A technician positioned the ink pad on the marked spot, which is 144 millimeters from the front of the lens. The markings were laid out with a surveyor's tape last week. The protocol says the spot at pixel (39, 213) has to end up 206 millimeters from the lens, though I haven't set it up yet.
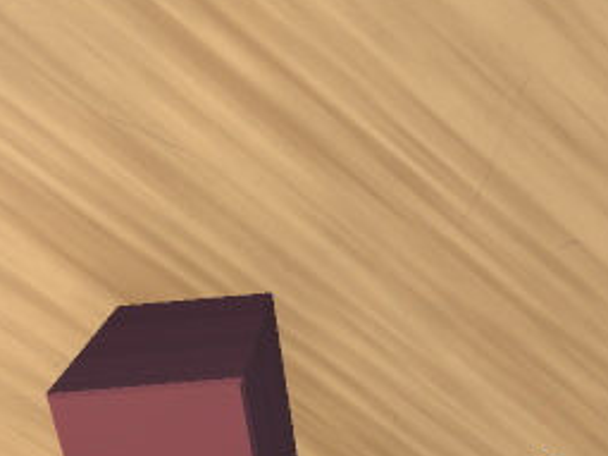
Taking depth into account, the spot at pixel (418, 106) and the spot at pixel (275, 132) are 32 millimeters apart.
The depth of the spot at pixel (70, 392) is 135 millimeters.
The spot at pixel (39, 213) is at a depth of 168 millimeters.
